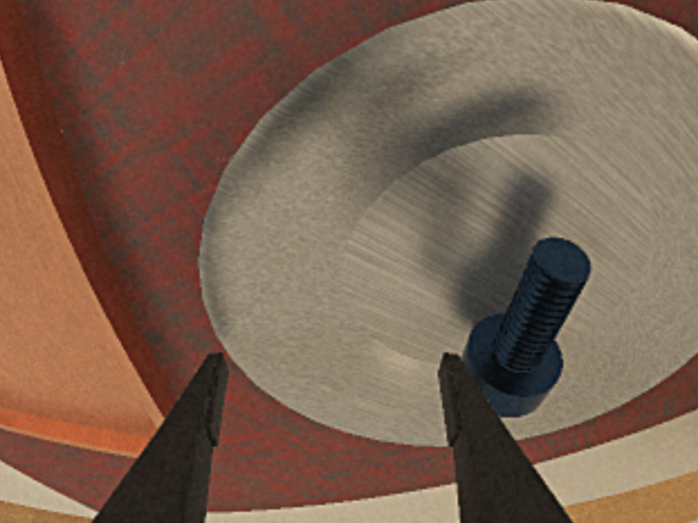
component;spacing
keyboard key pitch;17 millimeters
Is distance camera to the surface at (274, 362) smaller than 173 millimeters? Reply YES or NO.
YES
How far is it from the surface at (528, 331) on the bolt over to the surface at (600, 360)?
59 millimeters
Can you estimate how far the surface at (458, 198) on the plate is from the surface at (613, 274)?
60 millimeters
